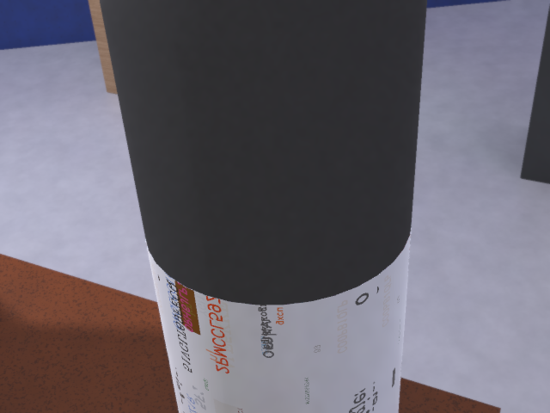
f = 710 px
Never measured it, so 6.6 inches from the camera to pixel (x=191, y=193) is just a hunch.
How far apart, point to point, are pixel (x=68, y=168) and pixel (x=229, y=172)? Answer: 68 inches
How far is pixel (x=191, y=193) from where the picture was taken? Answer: 7.3 inches
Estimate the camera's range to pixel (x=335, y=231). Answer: 7.5 inches
